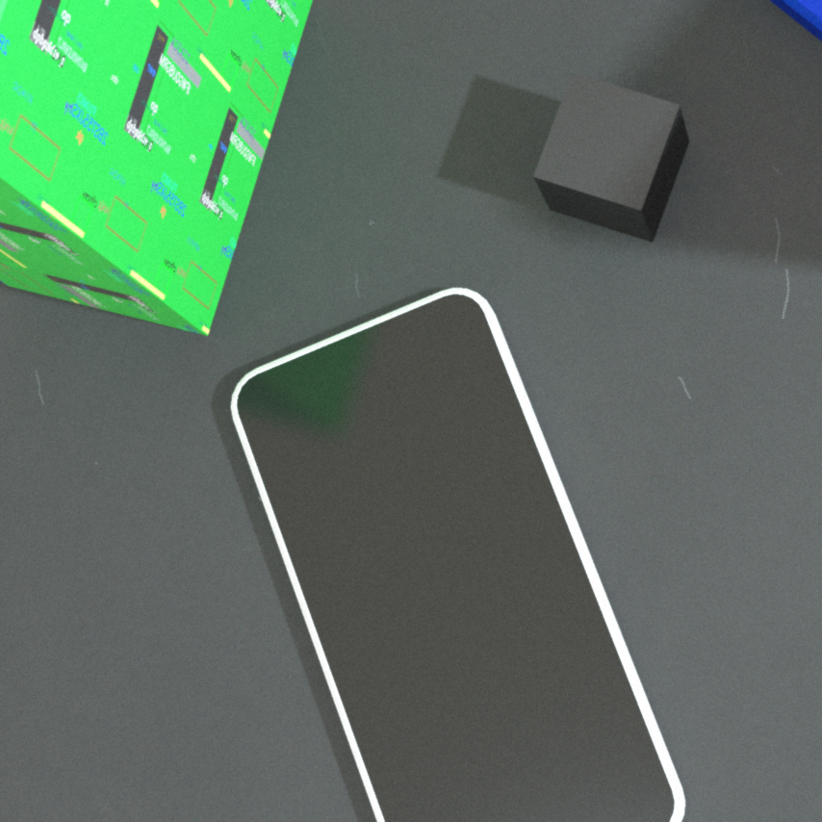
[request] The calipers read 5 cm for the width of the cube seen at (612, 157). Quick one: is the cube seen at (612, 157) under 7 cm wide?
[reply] yes
